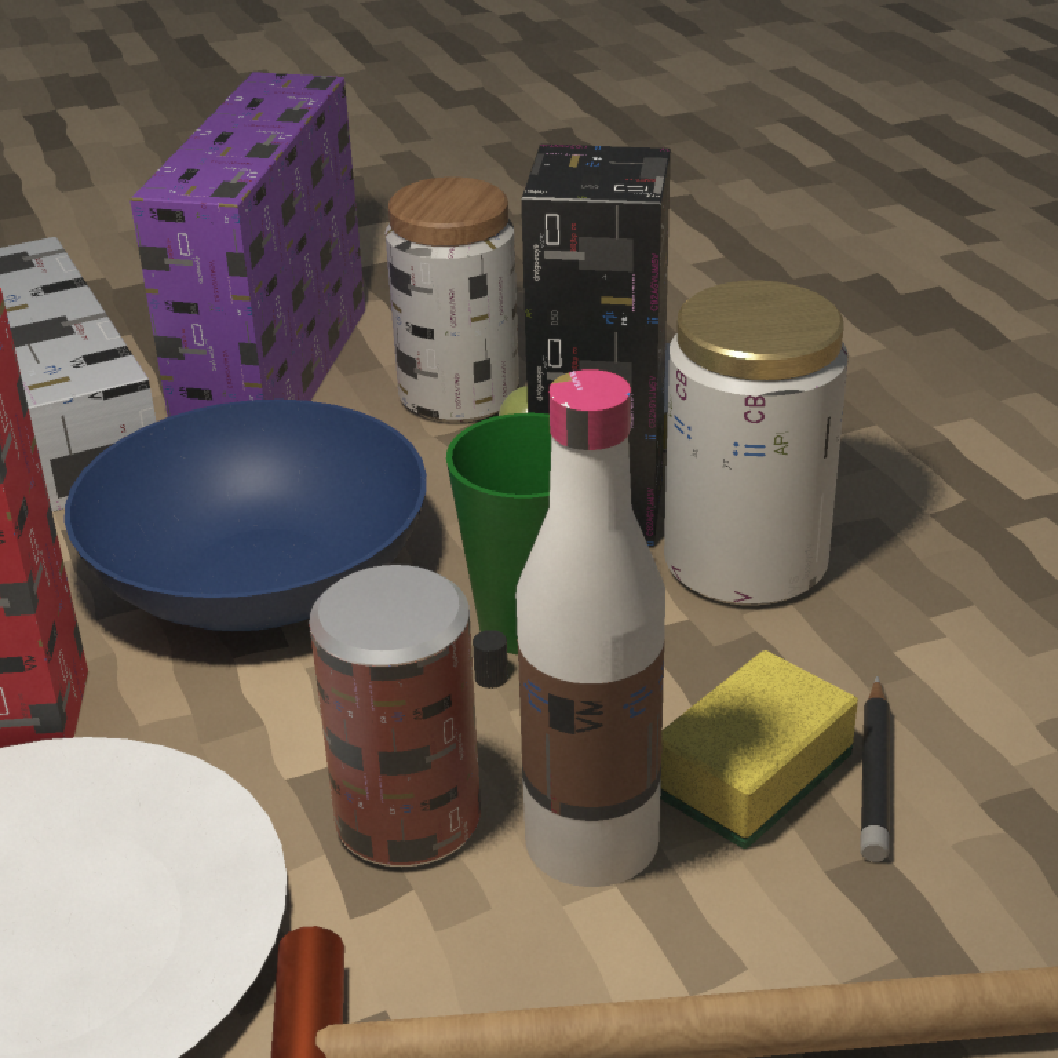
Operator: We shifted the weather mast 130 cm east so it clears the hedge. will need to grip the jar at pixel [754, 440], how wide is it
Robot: 8.7 cm
